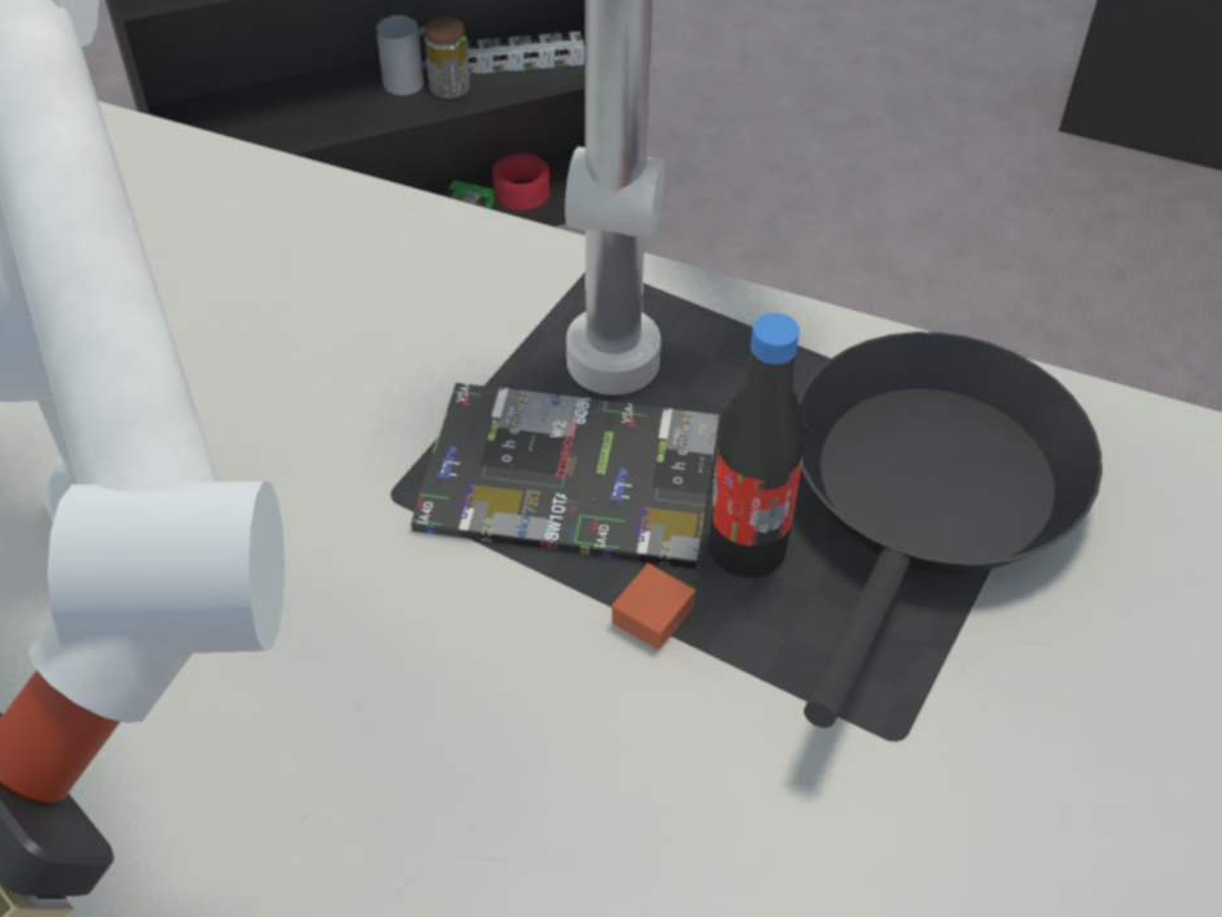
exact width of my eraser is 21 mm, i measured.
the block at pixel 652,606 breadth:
47 mm
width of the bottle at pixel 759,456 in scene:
58 mm
